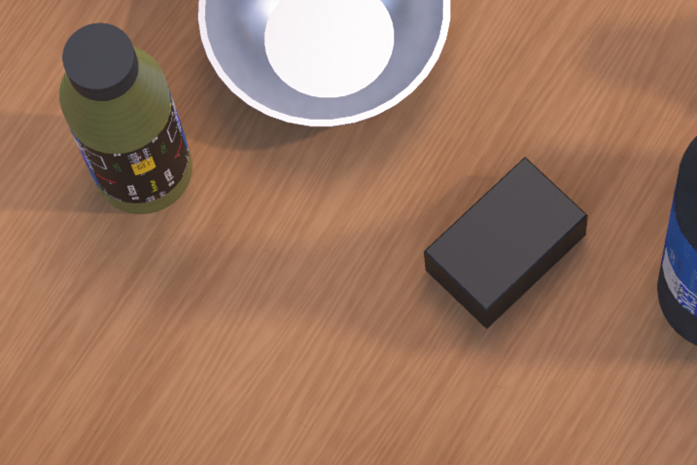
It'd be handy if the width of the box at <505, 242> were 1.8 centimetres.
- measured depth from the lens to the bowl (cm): 114.2
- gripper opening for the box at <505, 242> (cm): 4.4
